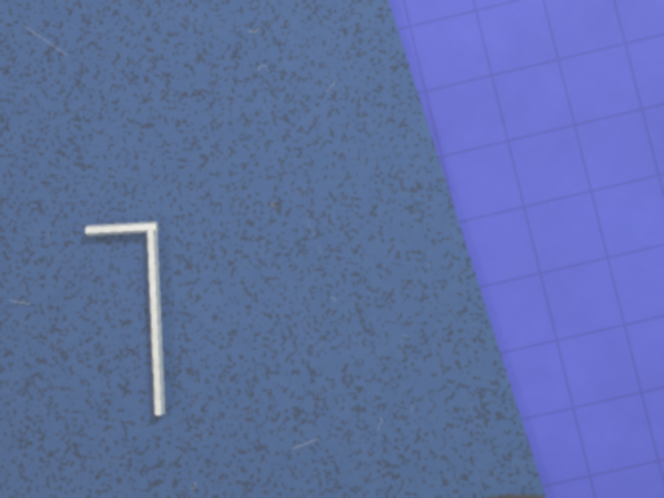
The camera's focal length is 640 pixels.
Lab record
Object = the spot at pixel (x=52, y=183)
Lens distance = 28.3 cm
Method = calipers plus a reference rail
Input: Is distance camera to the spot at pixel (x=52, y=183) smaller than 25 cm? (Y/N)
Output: N
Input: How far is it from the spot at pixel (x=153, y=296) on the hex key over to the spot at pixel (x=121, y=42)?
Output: 11.4 cm
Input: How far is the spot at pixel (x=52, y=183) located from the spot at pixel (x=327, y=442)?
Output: 16.6 cm
